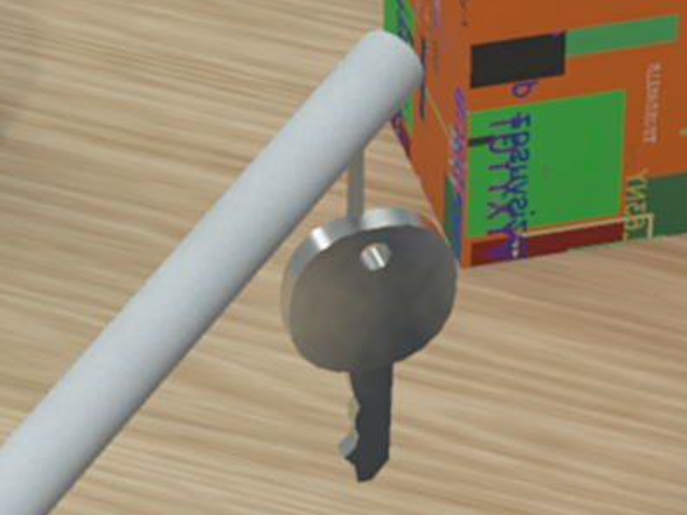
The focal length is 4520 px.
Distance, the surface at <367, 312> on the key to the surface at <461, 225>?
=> 311mm
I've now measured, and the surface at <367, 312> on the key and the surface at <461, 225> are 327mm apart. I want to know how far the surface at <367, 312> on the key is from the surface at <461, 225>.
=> 327mm
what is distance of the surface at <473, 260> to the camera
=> 934mm
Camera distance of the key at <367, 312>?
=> 602mm
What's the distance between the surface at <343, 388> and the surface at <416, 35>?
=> 83mm
